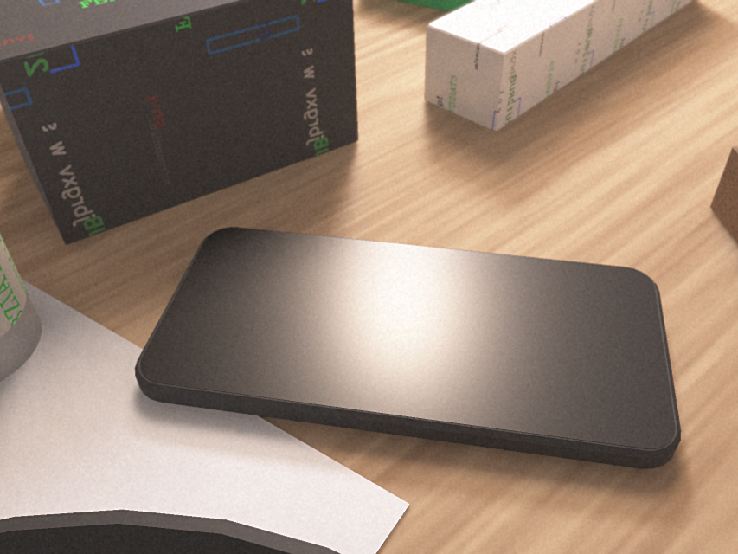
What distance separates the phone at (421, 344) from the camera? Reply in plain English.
That's 22.2 cm.

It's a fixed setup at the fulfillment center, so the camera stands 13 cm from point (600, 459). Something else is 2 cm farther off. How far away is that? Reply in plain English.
It works out to 15 cm.

